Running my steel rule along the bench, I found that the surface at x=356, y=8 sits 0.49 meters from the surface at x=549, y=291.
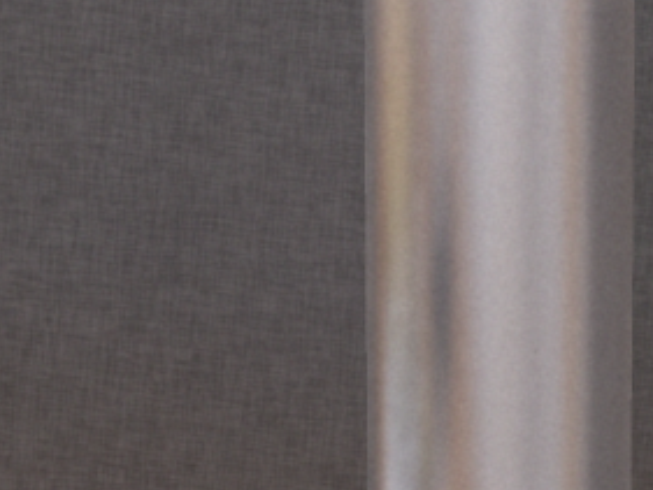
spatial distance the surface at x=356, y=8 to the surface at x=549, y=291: 0.49 meters
